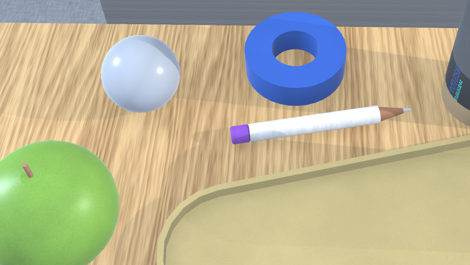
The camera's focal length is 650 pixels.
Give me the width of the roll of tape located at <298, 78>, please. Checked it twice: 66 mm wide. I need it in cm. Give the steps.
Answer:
True size ≈ 6.6 cm (as stated)
Answer: 6.6 cm
